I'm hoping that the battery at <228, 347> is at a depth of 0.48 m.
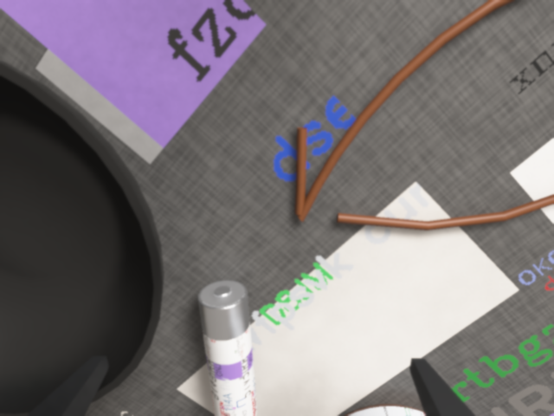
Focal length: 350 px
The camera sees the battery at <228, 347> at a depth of 0.149 m.
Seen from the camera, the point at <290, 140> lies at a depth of 0.138 m.
